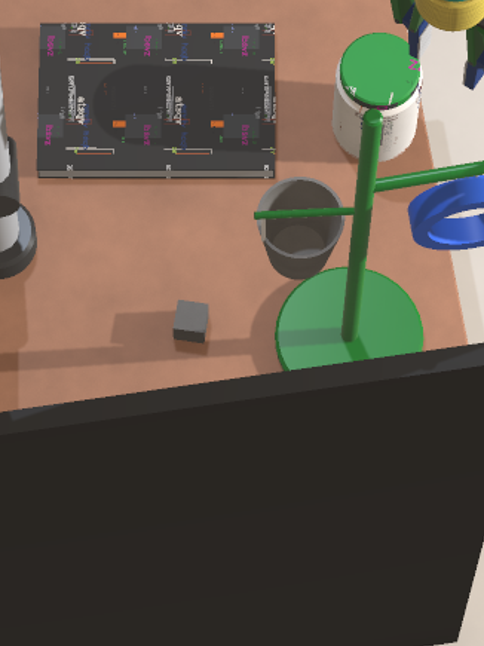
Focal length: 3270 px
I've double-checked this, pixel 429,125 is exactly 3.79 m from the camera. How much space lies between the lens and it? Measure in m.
3.79 m
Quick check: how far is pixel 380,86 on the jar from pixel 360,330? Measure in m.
Approx. 0.23 m
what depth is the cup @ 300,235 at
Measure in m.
Approx. 2.86 m
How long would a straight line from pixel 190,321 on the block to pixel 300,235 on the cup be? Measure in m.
Approx. 0.2 m
